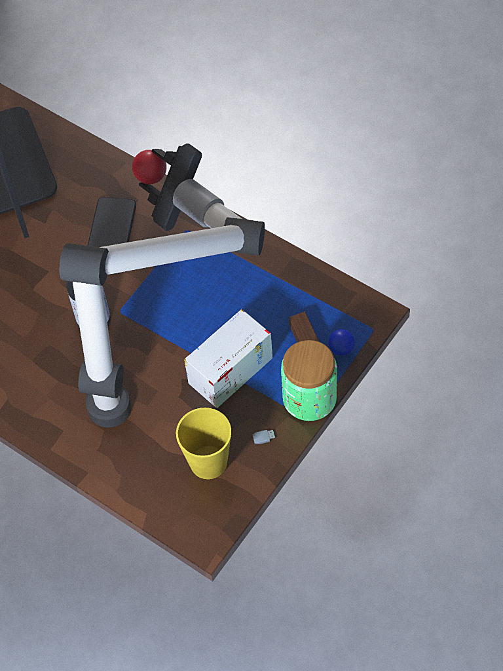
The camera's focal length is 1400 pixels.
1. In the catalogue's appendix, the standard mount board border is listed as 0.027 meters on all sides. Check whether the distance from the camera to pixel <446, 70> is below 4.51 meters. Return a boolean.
true
